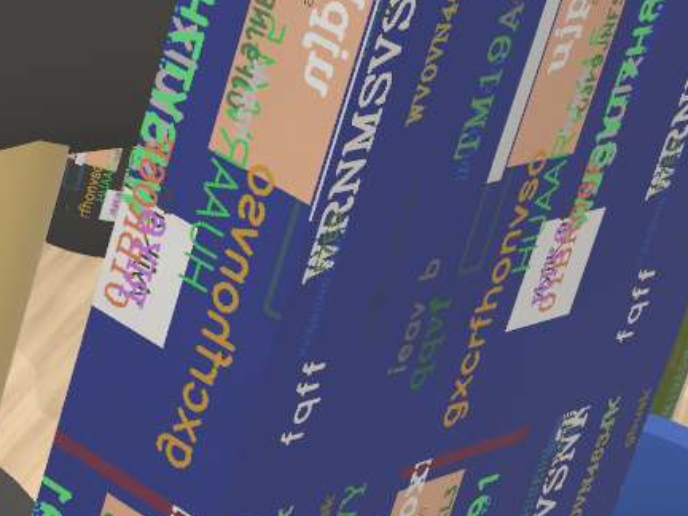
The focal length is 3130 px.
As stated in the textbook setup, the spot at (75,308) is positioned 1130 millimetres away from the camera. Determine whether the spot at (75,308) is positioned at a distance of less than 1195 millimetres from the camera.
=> yes
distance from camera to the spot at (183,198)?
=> about 735 millimetres
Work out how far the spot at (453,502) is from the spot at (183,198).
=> about 147 millimetres
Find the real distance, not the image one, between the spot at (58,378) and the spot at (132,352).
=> about 325 millimetres
